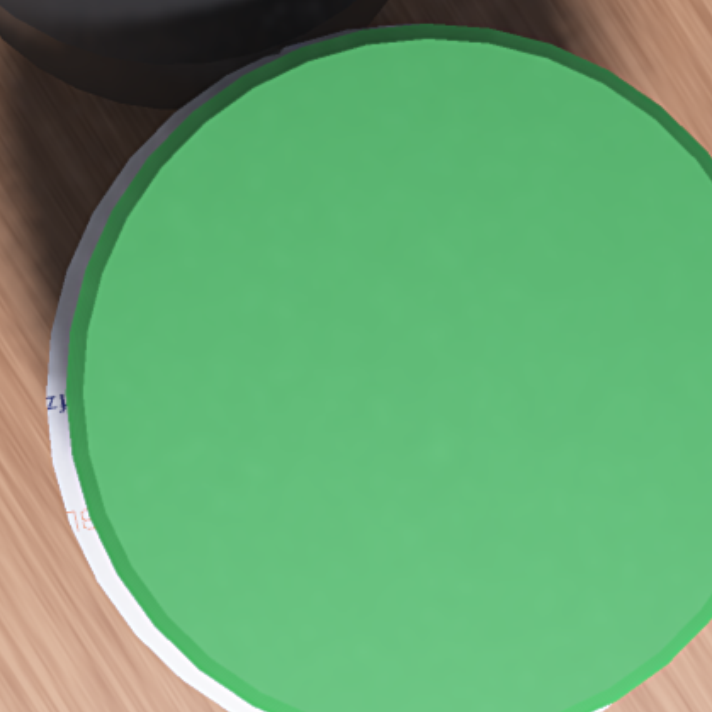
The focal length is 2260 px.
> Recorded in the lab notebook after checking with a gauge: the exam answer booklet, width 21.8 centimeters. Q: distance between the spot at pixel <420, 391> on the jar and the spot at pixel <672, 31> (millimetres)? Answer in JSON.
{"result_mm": 120}
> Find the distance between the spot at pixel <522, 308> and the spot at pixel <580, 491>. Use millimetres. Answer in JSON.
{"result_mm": 21}
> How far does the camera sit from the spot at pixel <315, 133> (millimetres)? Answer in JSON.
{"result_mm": 244}
